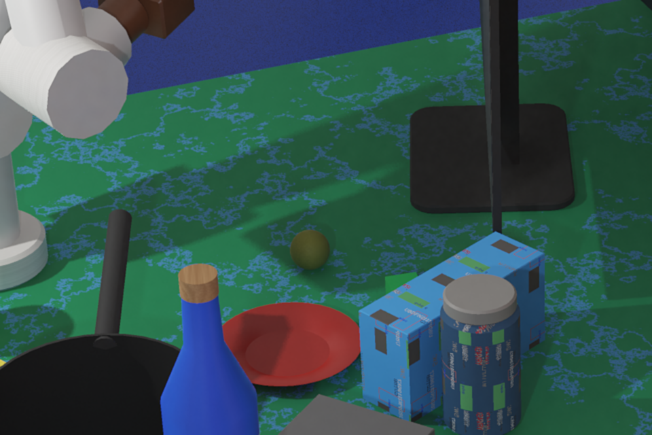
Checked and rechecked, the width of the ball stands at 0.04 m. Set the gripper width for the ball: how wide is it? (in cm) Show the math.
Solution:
True size = 4.0 cm (your figure)
Answer: 4.0 cm
